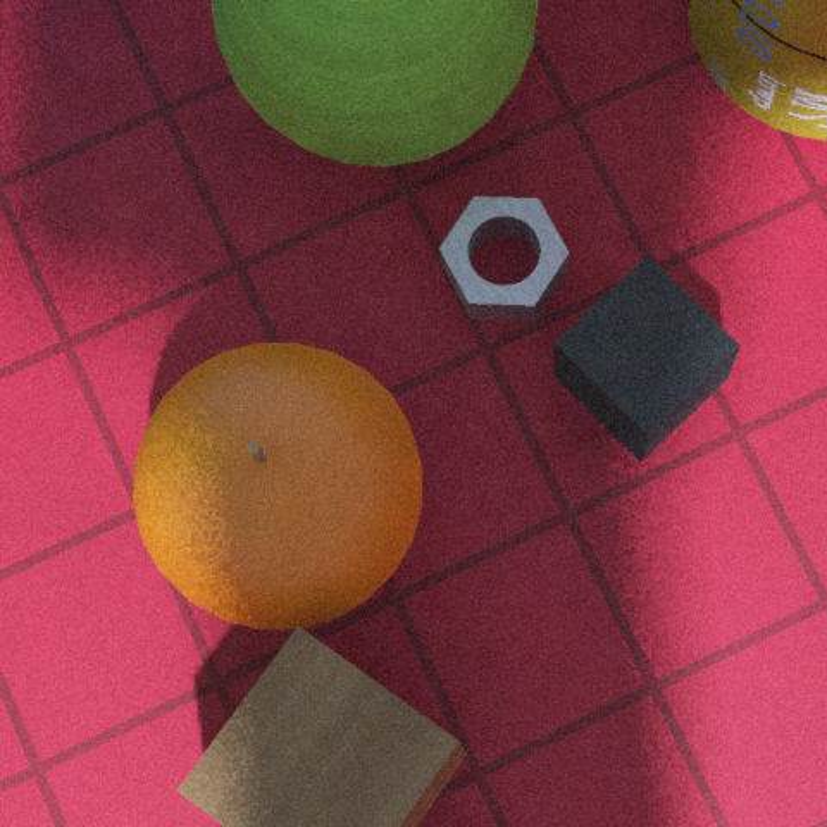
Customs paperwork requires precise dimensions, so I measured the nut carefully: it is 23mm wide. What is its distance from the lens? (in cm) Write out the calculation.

Actual size ~ 2.3 cm (as stated)
Endpoints: (441, 259), (567, 259)
Apparent size = 567 - 441 = 126 px
Focal length ~ 1980 px
Distance = focal length * actual size / apparent size = 1980 * 2.3 / 126 = 36.1 cm
